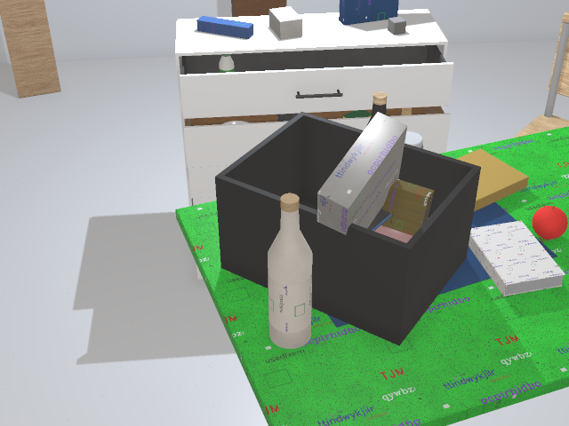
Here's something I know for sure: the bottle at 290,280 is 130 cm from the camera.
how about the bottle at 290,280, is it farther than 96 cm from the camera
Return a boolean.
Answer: True
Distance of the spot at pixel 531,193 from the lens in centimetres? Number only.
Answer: 178
